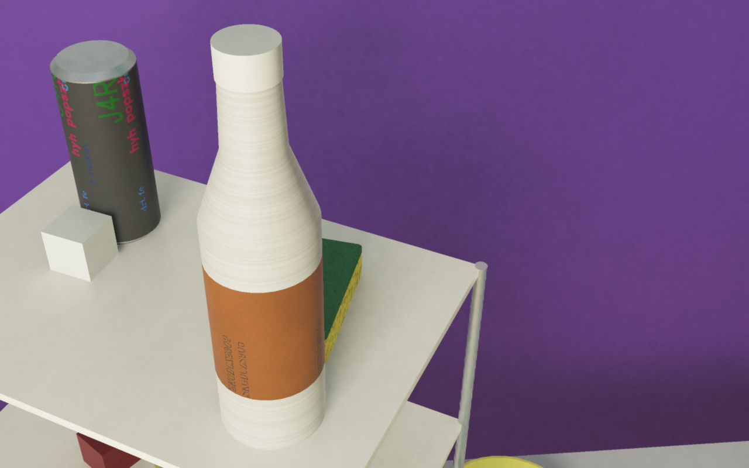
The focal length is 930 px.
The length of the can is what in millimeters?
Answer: 139 mm
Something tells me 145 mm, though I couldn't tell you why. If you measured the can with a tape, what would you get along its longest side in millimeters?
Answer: 139 mm
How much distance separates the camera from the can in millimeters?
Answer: 591 mm
